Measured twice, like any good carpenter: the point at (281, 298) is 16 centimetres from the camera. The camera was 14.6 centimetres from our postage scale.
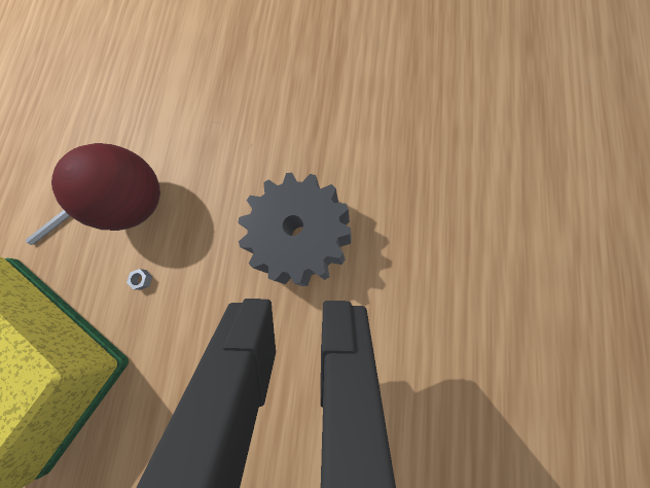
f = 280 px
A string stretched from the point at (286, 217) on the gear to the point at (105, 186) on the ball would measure 9 centimetres.
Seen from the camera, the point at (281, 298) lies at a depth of 16 centimetres.
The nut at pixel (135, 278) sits 17 centimetres from the camera.
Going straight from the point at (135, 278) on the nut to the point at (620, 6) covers 34.6 centimetres.
